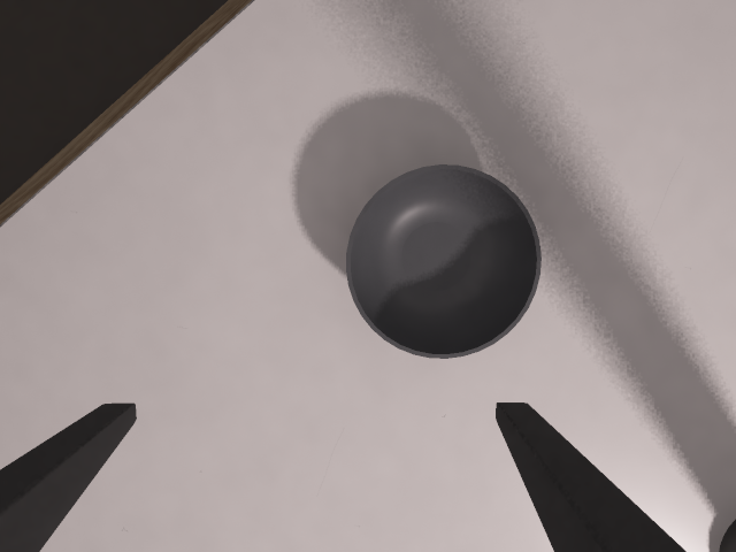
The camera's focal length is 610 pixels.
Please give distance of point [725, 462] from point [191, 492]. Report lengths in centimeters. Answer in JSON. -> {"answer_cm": 41.1}
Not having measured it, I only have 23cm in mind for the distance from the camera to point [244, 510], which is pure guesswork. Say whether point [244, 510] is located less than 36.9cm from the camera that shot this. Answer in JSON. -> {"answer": false}
